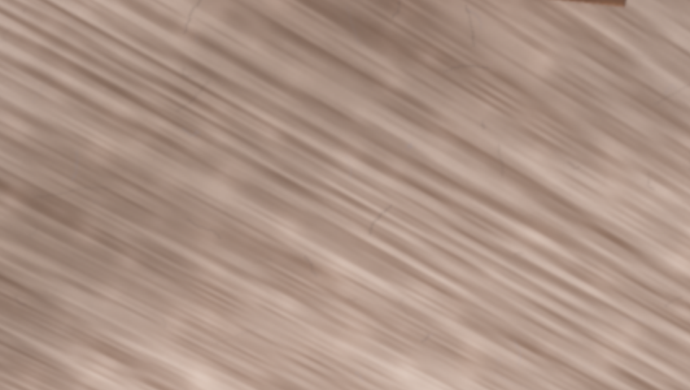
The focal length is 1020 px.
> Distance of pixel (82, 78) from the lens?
~26.7 cm.
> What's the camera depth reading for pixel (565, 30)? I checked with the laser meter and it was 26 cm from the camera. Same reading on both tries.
26 cm.
